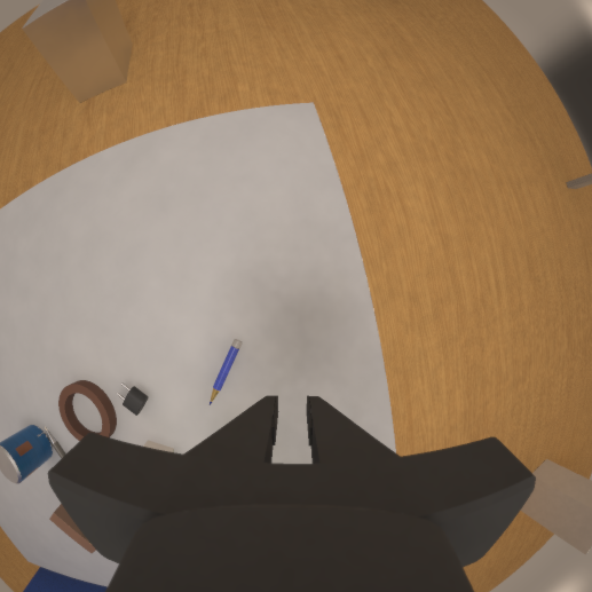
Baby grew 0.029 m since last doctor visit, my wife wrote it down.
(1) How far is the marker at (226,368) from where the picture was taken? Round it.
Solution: 0.34 m
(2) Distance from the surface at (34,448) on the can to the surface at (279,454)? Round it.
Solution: 0.43 m
